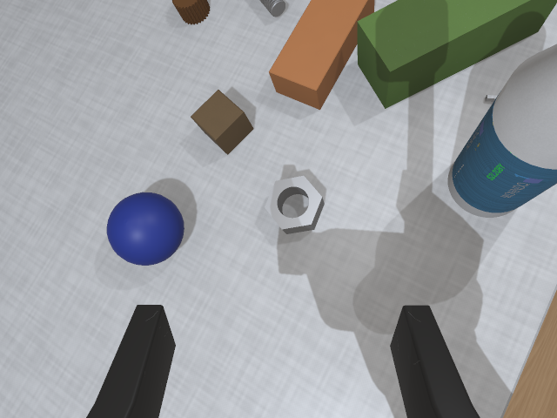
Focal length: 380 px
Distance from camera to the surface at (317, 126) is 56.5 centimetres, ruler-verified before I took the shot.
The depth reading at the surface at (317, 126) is 56.5 centimetres.
